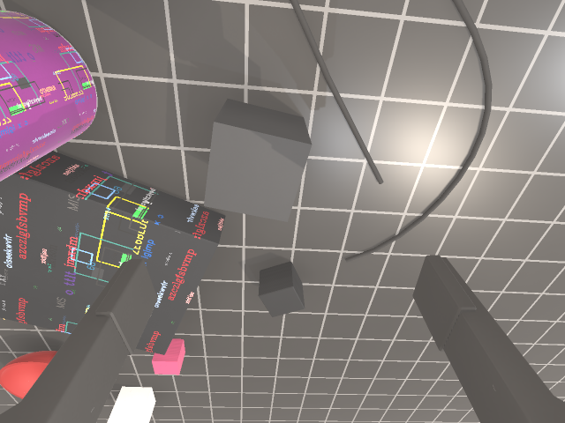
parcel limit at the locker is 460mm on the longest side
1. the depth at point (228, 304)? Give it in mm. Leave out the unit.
277
